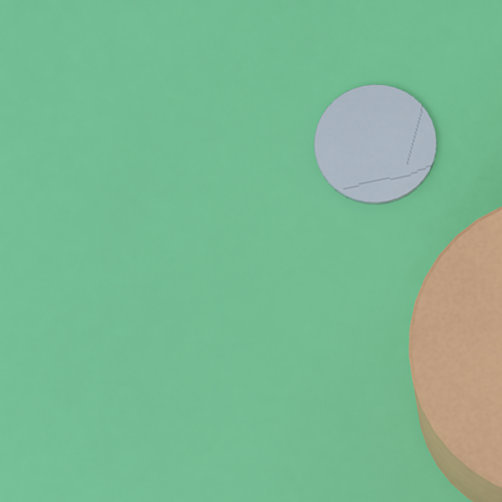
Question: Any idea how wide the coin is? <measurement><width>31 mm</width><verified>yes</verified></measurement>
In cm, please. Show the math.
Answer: True size = 3.1 cm (your figure)
There's nothing to calculate: the width is 3.1 cm.
